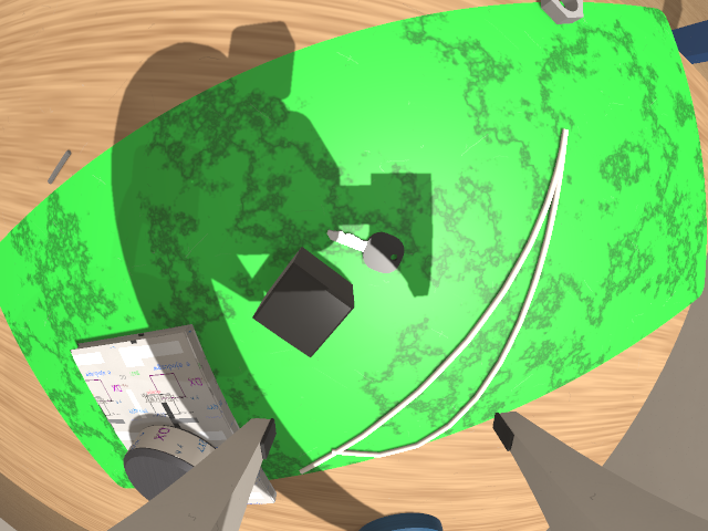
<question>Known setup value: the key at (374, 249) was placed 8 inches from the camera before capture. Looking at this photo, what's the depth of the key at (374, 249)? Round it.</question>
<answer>8 inches</answer>
